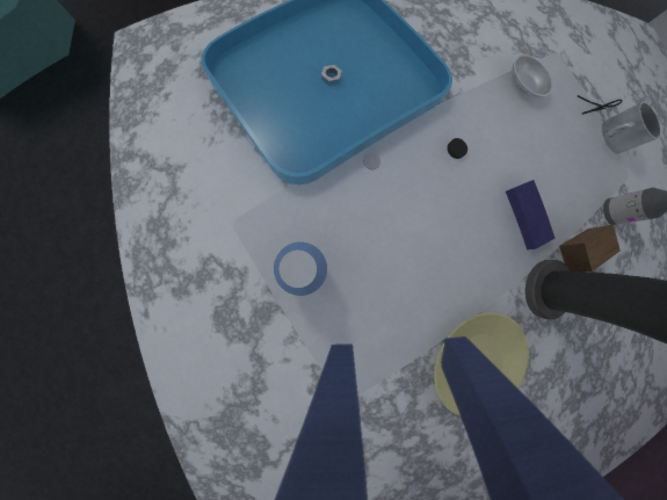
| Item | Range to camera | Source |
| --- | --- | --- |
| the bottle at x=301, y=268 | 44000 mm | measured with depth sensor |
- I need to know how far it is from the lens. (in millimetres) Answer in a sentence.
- Roughly 264 mm. The 44000 mm figure must have the wrong number or unit.
